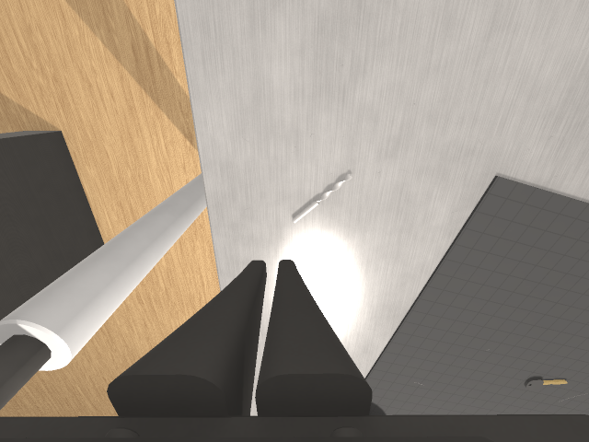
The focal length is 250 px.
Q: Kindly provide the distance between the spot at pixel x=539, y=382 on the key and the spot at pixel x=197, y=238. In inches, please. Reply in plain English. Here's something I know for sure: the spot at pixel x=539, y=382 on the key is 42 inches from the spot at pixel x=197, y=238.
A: The segment joining the spot at pixel x=539, y=382 on the key and the spot at pixel x=197, y=238 has a length of 42 inches.
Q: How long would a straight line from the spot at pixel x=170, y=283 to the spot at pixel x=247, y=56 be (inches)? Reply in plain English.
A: The vector from the spot at pixel x=170, y=283 to the spot at pixel x=247, y=56 has a length of 48.9 inches.
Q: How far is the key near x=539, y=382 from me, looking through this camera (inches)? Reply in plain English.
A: Measured from the camera, the key near x=539, y=382 is 11.4 inches away.
